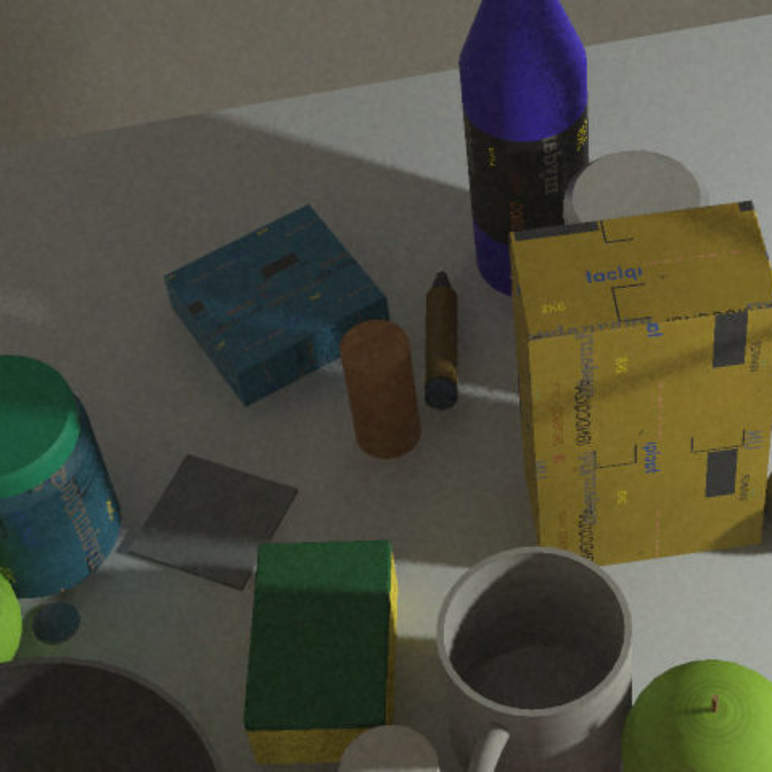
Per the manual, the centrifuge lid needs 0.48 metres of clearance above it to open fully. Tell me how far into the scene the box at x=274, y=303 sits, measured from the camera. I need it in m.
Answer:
Maybe 0.995 metres.
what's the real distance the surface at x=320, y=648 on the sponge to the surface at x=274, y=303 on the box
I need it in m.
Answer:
Somewhere around 0.207 metres.
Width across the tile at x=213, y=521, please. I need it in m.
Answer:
The tile at x=213, y=521: about 0.059 metres.
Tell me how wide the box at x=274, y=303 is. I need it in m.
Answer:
0.088 metres or so.
